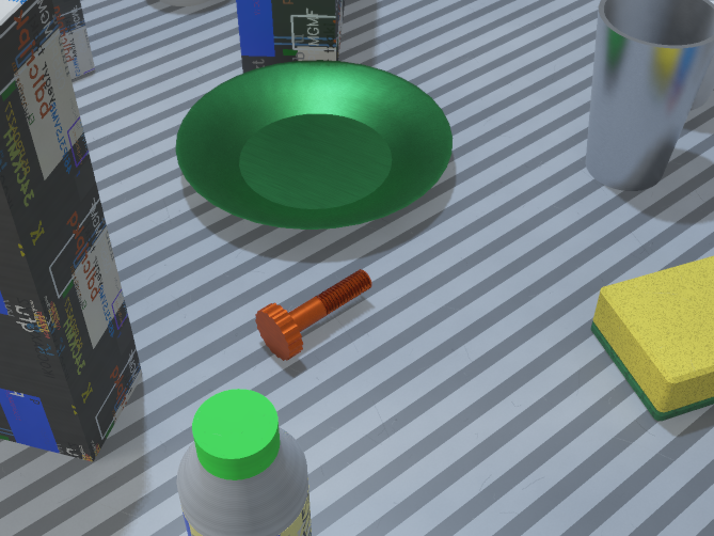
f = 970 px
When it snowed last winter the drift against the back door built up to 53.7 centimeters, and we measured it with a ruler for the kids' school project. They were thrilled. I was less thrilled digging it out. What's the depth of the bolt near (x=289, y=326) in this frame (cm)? Roughly 47.8 centimeters.
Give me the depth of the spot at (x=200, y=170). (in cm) Roughly 57.6 centimeters.
